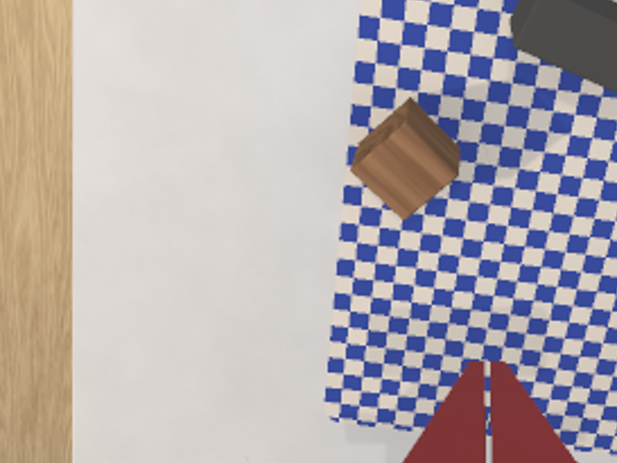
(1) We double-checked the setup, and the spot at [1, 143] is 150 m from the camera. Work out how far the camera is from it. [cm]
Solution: 150 m can't be right. It looks like about 150.7cm.
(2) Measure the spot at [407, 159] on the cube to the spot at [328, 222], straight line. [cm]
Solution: around 7.7cm
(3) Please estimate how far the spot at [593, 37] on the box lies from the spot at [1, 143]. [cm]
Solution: around 134.7cm
